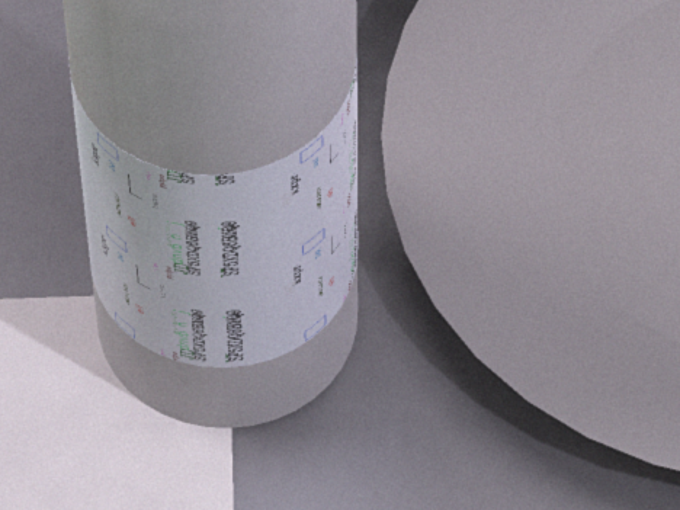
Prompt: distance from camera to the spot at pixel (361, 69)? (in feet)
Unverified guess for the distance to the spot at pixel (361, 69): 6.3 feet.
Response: 4.9

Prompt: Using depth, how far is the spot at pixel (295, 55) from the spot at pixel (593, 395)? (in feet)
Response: 0.7

